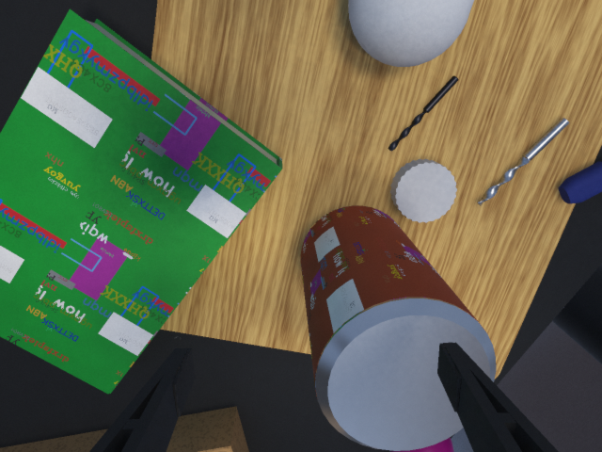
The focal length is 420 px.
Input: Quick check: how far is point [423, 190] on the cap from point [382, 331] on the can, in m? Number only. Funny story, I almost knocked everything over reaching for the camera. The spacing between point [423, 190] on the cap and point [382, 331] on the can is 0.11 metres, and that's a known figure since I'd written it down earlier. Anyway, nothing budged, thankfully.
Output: 0.11
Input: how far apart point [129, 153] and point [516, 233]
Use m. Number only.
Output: 0.208
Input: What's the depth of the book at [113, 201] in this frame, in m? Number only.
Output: 0.194
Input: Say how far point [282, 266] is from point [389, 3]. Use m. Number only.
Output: 0.141
